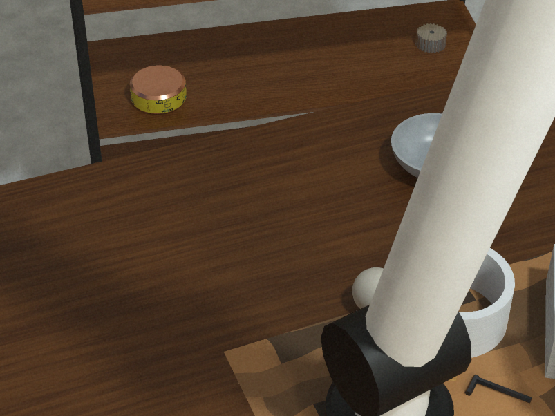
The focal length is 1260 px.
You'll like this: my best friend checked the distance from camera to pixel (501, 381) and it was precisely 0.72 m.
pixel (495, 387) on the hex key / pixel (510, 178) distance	0.25 m.
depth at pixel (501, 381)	0.72 m.
